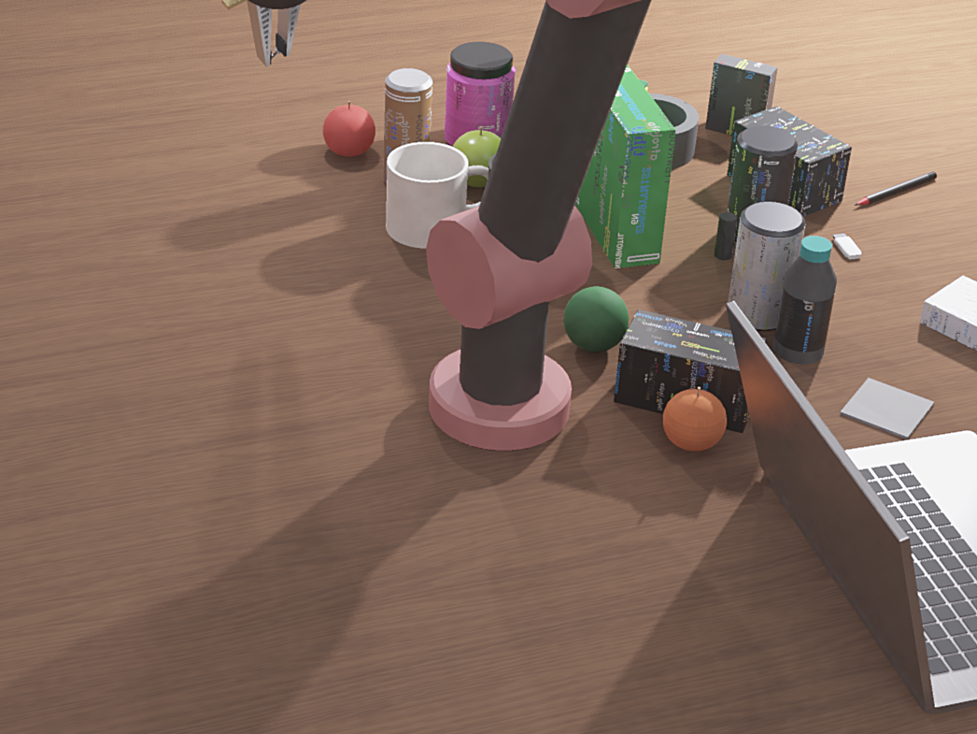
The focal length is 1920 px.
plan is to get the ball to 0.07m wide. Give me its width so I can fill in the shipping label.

roughly 0.06m

